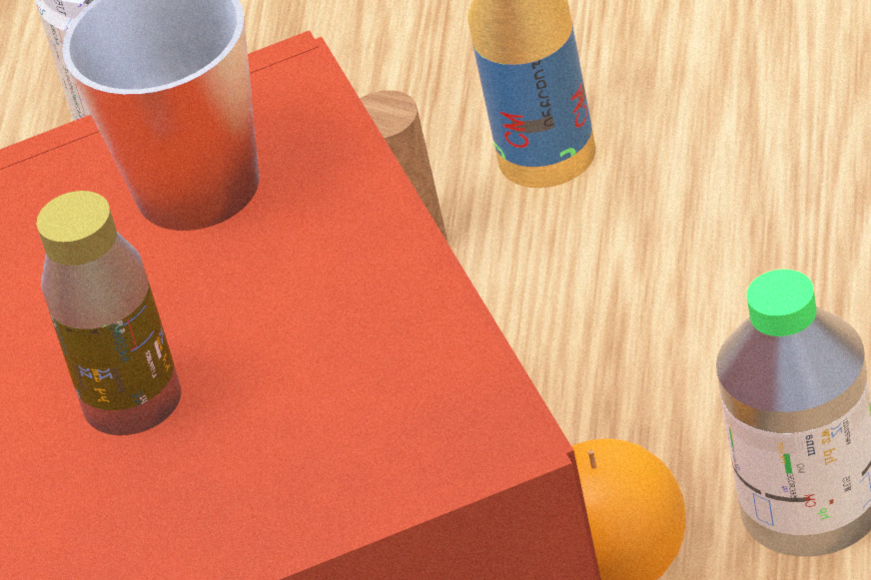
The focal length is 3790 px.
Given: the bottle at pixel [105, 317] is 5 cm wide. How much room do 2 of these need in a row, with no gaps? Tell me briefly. That would be 10 cm.
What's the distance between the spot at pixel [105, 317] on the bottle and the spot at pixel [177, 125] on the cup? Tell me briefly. Straight line: 14 cm.
